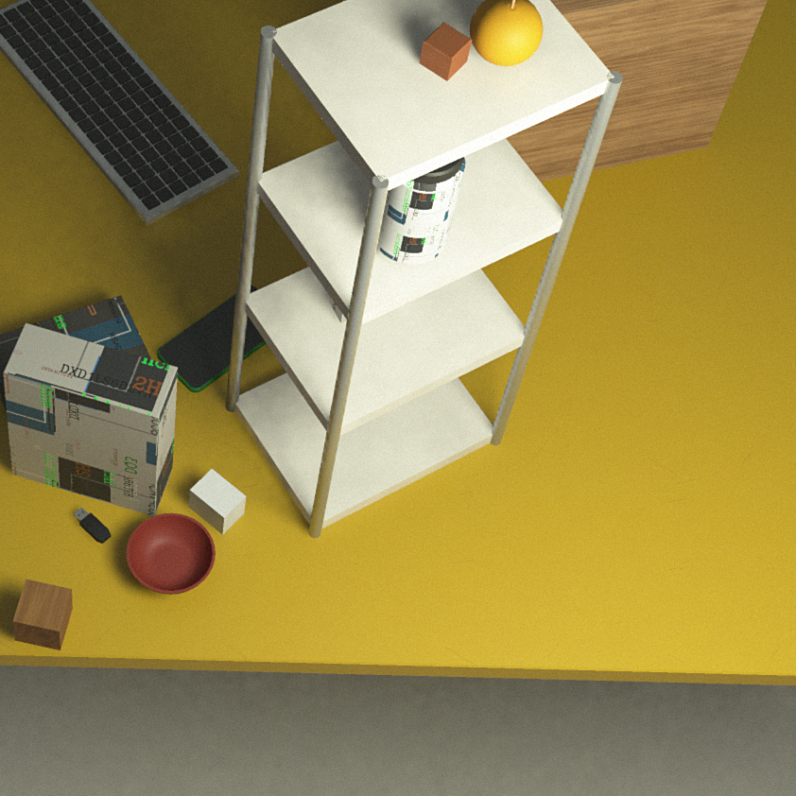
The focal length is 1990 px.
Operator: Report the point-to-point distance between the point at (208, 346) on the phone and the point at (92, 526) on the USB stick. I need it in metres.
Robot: 0.25 meters
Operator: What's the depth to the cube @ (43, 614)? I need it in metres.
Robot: 1.97 meters
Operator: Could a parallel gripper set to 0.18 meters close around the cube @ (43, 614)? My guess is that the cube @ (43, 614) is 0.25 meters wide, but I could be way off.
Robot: yes
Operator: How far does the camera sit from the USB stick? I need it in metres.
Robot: 2.07 meters
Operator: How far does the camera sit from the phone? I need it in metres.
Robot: 2.2 meters
